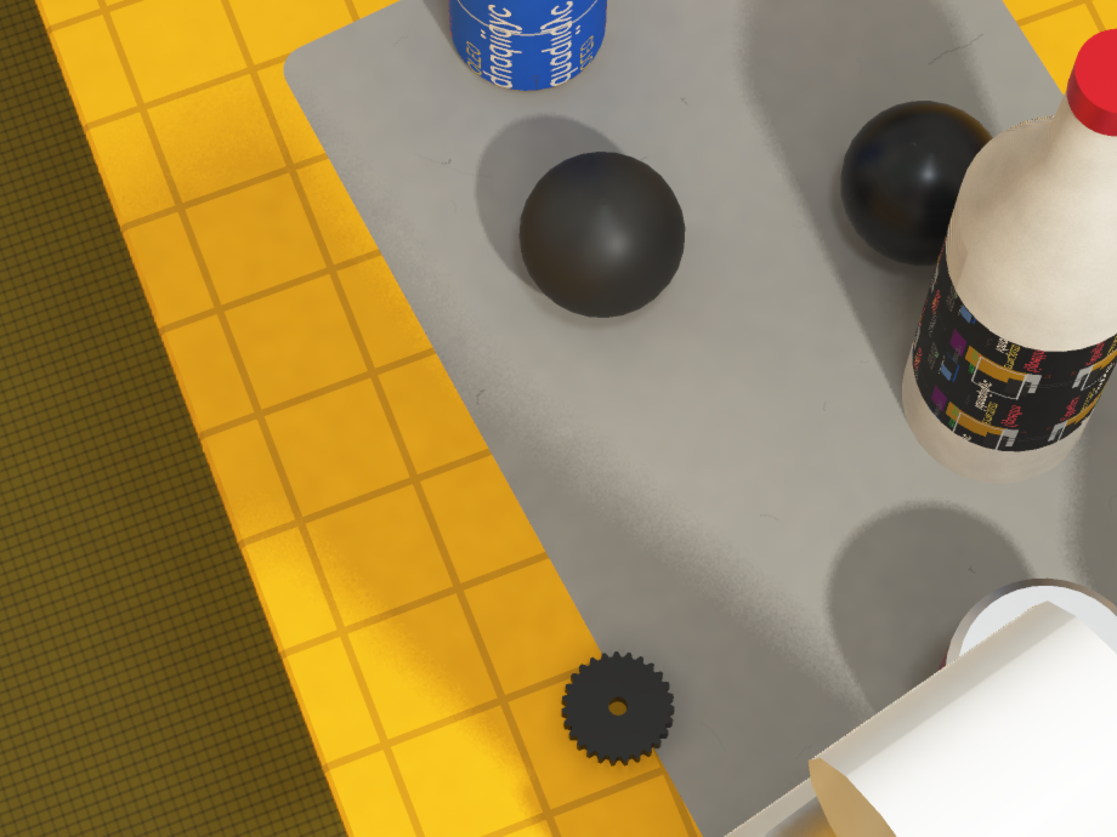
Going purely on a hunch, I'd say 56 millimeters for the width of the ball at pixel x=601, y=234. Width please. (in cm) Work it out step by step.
Distance ≈ 126.0 cm
Edge pixels: (520, 234), (684, 234)
Size in the image = 684 - 520 = 164 px
Focal length ≈ 3180 px
Actual size = distance · size in the image / focal length = 126.0 · 164 / 3180 = 6.5 cm
